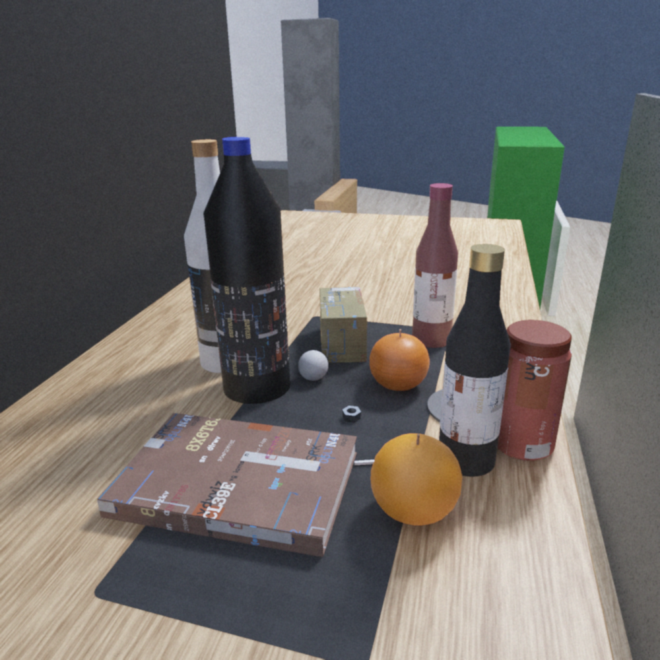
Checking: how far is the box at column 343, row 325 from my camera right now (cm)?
77.8
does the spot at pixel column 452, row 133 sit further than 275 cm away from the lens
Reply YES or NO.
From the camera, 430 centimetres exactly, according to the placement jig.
YES
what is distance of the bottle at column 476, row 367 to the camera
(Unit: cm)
52.4
